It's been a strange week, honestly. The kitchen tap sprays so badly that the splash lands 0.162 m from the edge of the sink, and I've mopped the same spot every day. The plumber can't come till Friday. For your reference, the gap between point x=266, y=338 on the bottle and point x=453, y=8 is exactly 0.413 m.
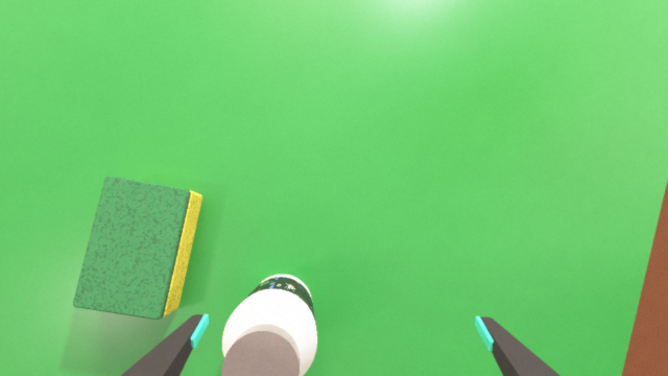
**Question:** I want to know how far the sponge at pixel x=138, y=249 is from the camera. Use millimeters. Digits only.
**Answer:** 333

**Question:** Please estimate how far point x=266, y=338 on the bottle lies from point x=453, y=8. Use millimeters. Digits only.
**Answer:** 413

